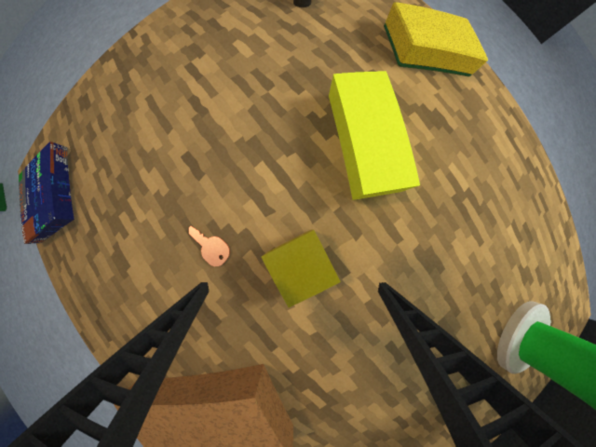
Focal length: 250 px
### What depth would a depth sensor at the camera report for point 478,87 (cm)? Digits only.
19.7

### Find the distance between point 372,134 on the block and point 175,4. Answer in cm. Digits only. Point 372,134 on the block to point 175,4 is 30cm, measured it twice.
30

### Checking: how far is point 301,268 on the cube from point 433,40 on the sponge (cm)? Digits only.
22.6

